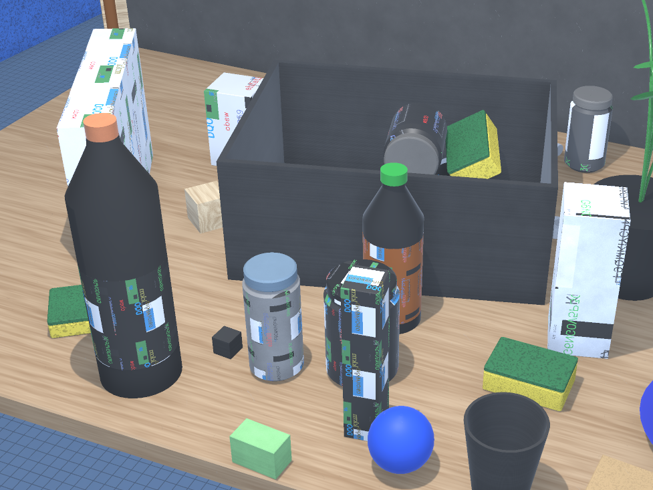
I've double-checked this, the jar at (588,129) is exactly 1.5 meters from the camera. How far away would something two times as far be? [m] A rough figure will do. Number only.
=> 3
